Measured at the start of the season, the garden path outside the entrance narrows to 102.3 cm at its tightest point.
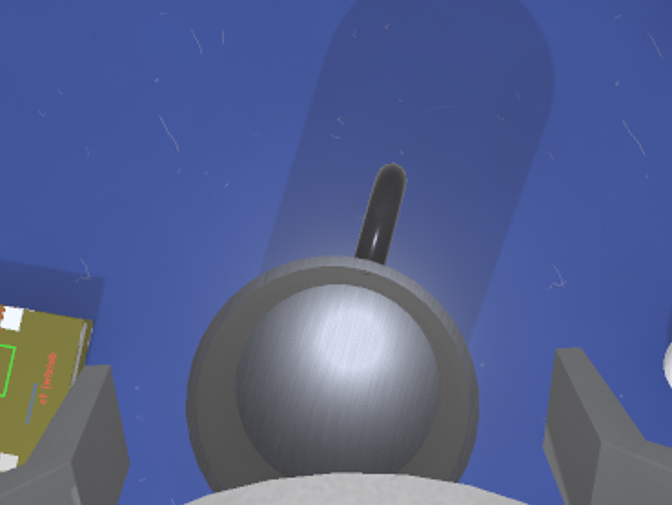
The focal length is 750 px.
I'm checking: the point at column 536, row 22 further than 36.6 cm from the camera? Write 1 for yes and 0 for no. 0
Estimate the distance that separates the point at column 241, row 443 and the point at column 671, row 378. 15.5 cm
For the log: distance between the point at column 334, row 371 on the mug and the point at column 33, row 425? 11.2 cm
